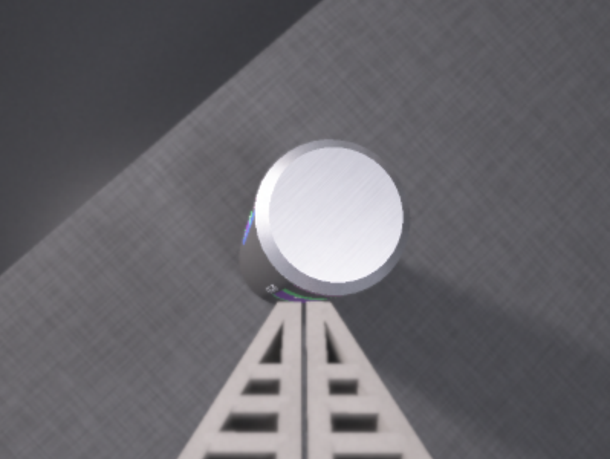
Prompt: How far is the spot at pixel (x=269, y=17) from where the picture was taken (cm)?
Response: 121.2

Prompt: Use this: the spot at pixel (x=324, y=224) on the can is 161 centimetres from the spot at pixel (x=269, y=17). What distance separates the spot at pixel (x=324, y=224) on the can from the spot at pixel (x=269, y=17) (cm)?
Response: 161

